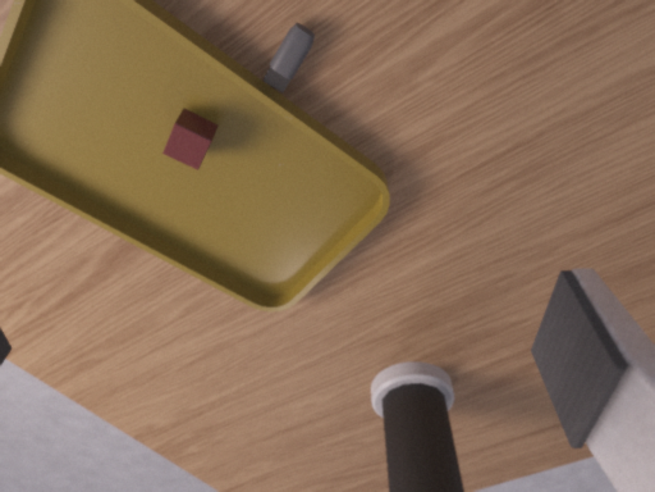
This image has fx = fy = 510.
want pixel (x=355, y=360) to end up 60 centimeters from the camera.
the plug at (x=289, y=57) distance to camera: 33.3 centimeters
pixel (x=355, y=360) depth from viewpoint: 54.3 centimeters
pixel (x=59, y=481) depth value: 219.7 centimeters
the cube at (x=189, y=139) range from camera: 35.4 centimeters
